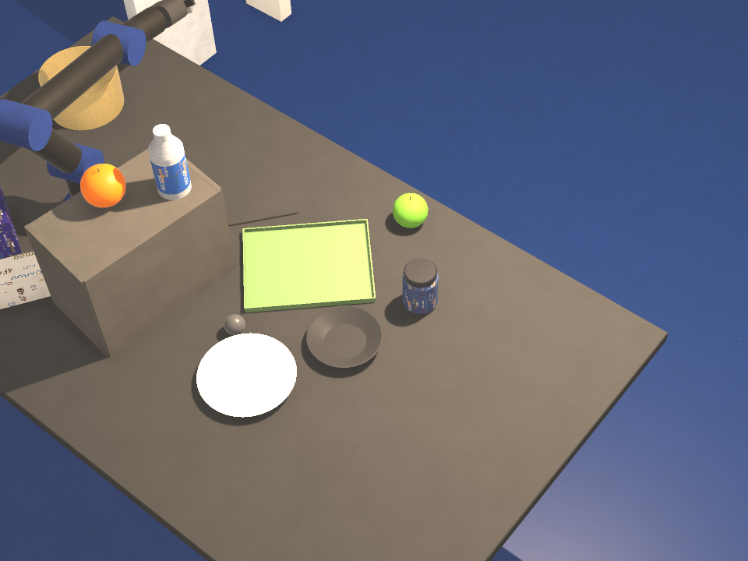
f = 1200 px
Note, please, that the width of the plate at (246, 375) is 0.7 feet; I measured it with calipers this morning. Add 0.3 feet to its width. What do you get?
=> 1 foot
